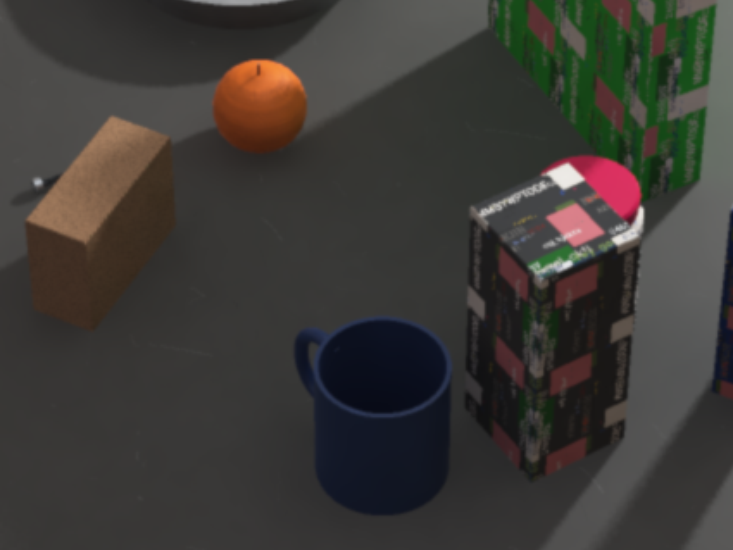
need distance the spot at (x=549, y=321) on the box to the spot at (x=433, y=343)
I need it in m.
0.1 m
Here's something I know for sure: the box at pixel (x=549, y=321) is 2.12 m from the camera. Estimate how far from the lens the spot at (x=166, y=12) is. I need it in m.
2.54 m
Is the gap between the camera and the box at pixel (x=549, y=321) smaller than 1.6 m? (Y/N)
N
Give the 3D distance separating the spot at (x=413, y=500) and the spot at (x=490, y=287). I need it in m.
0.15 m
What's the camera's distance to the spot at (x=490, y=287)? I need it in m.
2.16 m
